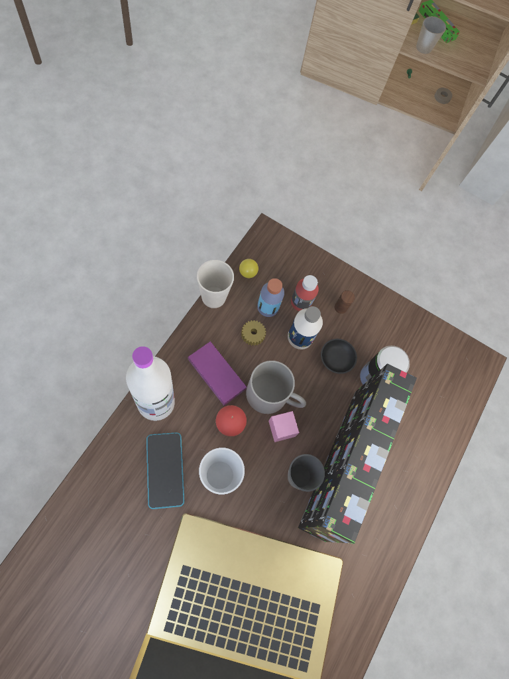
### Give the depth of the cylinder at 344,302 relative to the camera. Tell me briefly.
In camera coordinates, the cylinder at 344,302 has a depth of 1135 mm.

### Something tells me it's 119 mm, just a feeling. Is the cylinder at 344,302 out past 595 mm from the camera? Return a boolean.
True

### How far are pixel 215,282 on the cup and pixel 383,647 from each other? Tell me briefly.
The Euclidean distance from pixel 215,282 on the cup to pixel 383,647 measures 1179 mm.

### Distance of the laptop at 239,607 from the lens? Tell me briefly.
The laptop at 239,607 is at a depth of 951 mm.

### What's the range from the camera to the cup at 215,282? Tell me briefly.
Along the camera's viewing axis, the cup at 215,282 is 1158 mm out.

